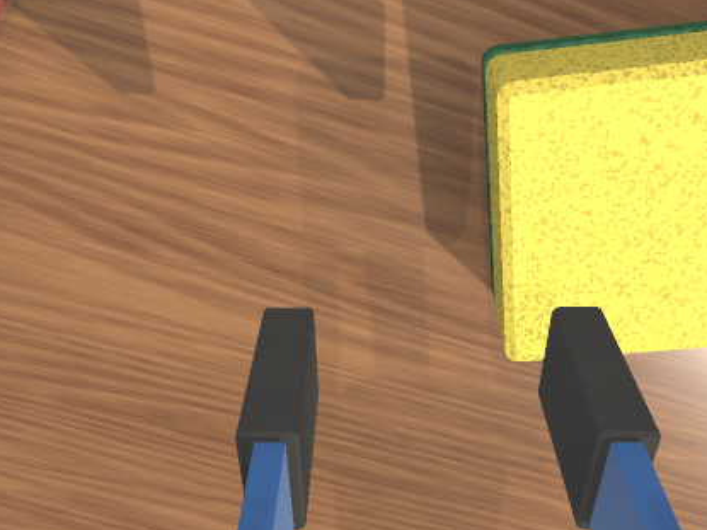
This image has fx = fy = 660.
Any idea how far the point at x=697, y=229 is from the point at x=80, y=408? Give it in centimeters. 17.5
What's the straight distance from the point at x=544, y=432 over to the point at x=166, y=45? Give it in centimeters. 15.1
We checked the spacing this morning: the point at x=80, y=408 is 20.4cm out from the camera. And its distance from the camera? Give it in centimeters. 20.4
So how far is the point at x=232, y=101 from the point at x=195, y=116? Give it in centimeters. 1
